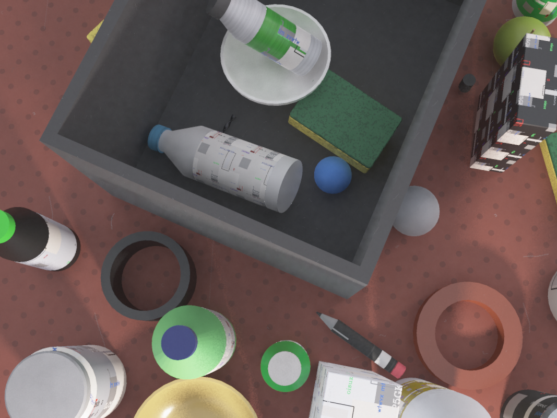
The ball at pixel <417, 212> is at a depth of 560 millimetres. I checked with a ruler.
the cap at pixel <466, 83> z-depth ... 609 millimetres
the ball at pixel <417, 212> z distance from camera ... 560 millimetres
